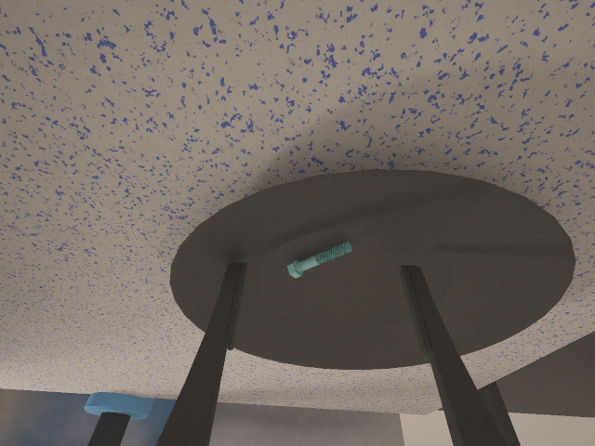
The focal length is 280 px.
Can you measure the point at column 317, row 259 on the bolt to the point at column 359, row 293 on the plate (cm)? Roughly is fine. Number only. 5
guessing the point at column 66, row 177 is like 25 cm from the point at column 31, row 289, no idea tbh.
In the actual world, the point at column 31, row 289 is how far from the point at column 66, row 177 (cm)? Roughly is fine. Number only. 13
